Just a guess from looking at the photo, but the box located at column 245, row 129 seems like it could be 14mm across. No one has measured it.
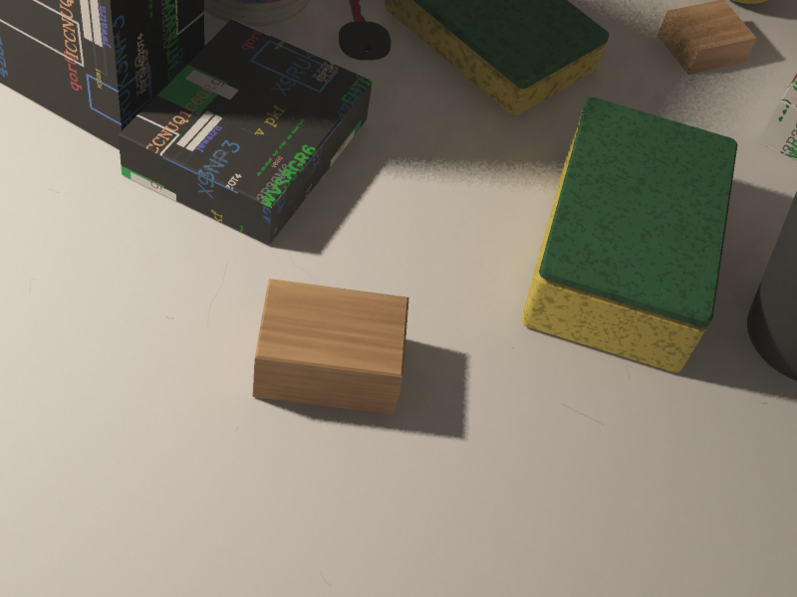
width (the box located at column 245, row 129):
81mm
